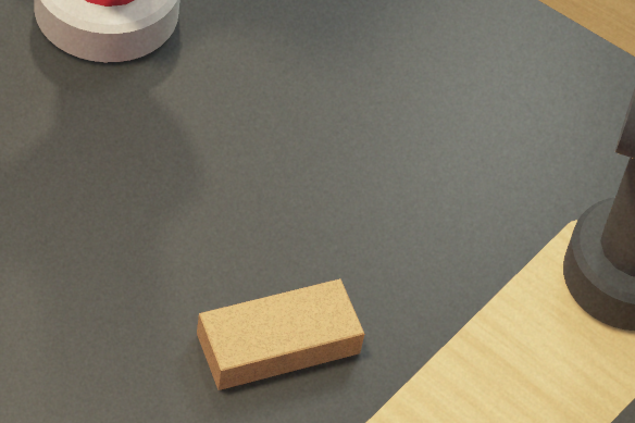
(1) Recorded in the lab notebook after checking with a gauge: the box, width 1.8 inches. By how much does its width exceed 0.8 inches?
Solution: 1 inch
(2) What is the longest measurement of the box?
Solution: 3.5 inches
